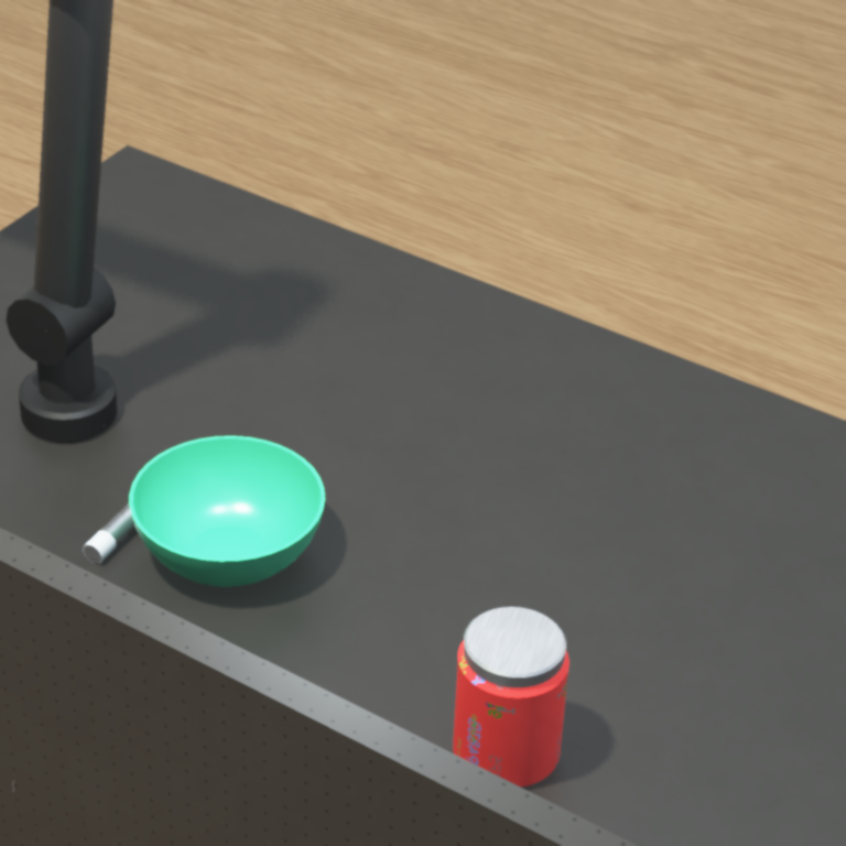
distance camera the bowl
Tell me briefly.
Roughly 208 centimetres from the viewpoint.
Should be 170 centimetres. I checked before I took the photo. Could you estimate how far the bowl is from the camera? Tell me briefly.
No need to estimate: it's 170 centimetres.
